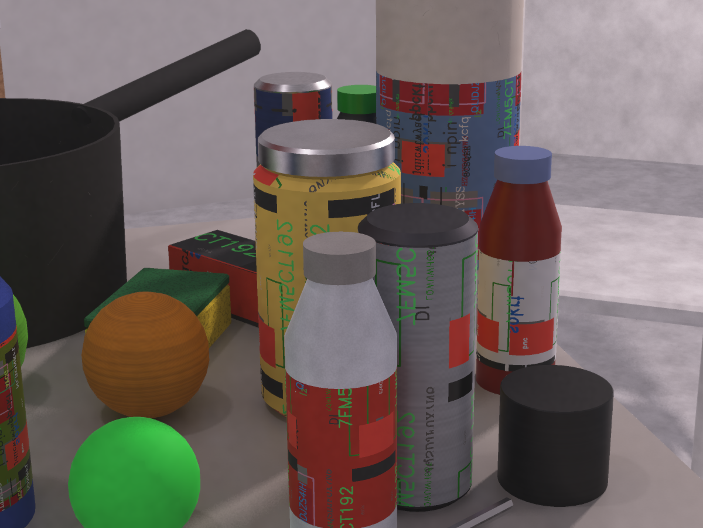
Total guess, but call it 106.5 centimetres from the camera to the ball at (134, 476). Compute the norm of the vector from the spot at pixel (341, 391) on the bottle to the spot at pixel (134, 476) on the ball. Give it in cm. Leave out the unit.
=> 9.3
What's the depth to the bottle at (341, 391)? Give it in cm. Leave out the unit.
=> 51.3
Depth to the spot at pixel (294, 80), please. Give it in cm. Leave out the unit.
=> 84.7
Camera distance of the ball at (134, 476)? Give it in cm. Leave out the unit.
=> 52
